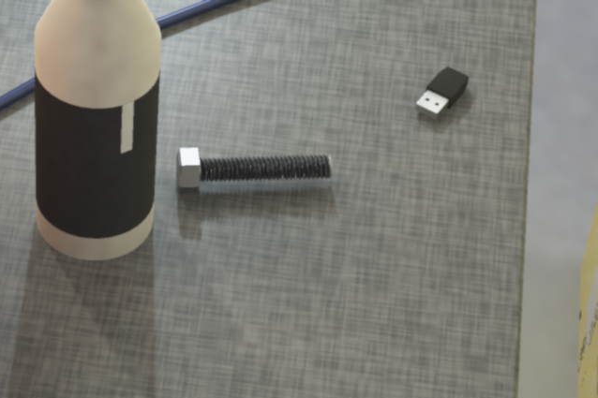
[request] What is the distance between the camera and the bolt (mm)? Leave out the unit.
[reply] 1074
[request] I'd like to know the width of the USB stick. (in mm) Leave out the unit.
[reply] 15
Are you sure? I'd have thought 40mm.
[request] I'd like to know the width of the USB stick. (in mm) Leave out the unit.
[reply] 15
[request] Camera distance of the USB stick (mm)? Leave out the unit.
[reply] 1121
